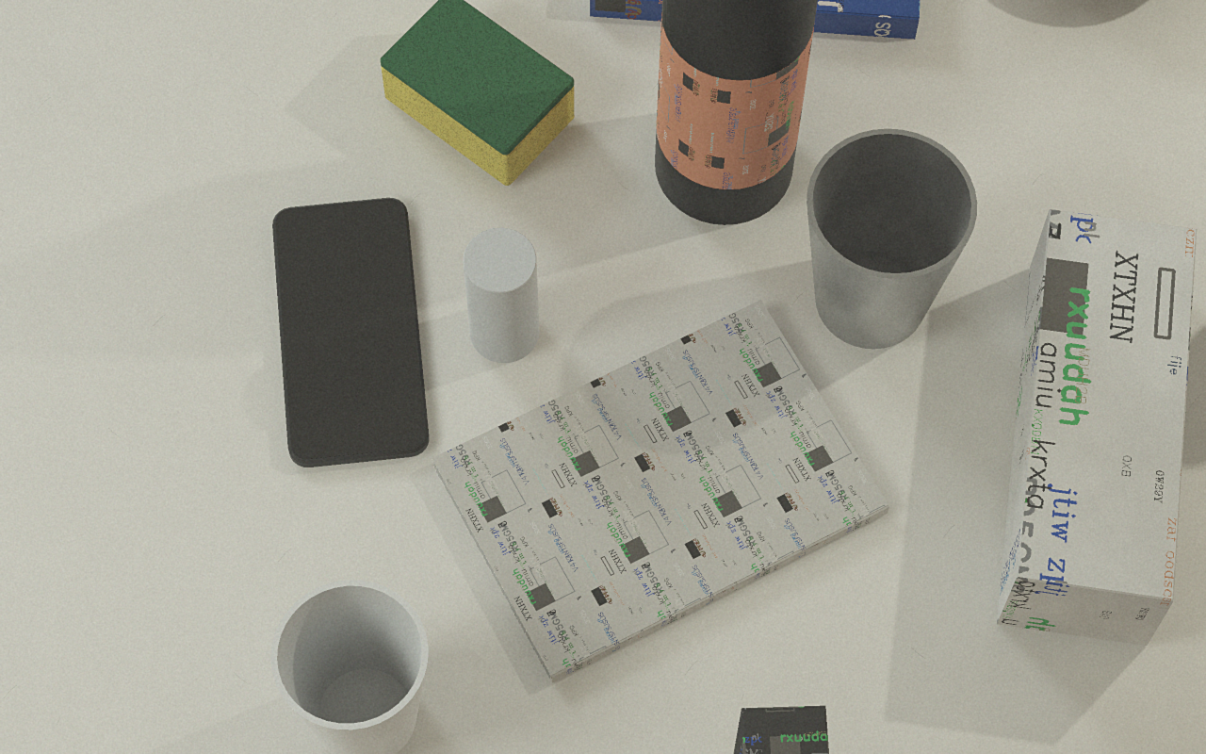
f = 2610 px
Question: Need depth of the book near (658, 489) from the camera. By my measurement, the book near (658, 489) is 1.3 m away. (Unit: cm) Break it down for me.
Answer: Distance = 130.0 cm (from the question)
There's nothing to calculate: the depth is 130.0 cm.
